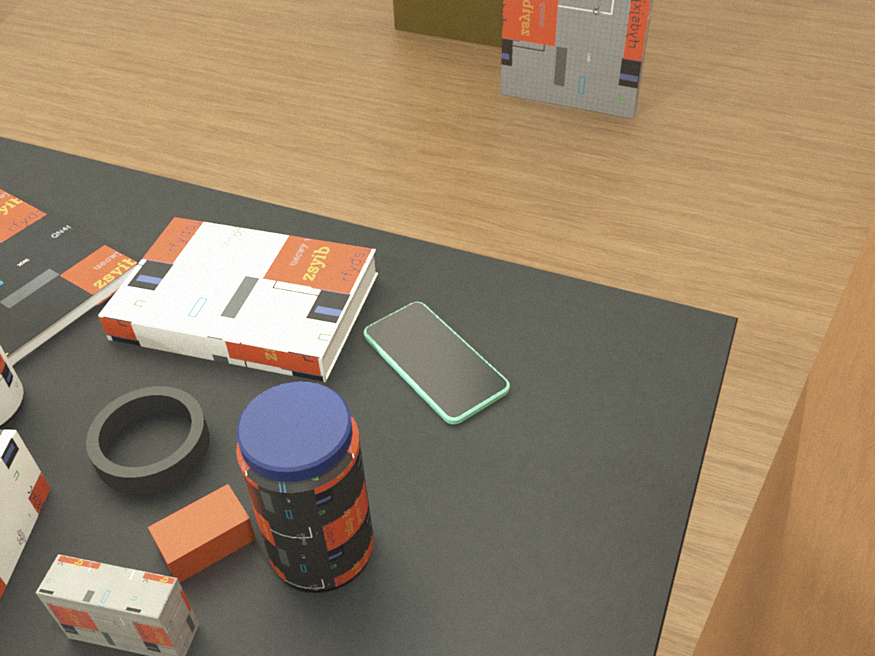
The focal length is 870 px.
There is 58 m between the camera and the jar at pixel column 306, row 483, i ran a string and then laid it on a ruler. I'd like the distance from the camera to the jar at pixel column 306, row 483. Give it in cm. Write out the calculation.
58 m can't be right, so I'll go by the picture.
True size ≈ 7.7 cm
Edge pixels: (251, 503), (363, 468)
Size in the image = √((363 − 251)² + (503 − 468)²) = 117 px
Depth = focal length × true size ÷ size in the image = 870 × 7.7 ÷ 117 = 57.3 cm
